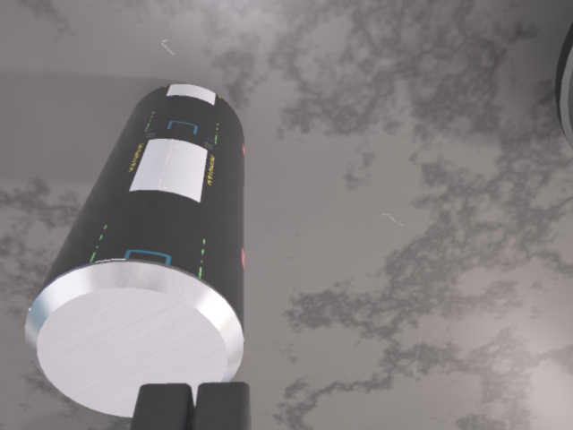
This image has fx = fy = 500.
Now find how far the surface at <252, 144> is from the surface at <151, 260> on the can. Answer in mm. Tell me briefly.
134 mm
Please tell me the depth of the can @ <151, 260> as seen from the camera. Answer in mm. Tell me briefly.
Around 113 mm.
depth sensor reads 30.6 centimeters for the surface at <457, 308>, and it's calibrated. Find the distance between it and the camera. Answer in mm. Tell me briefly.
The depth is 306 mm.
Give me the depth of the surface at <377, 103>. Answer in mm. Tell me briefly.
The depth is 233 mm.
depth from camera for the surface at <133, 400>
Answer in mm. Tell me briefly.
That's 130 mm.
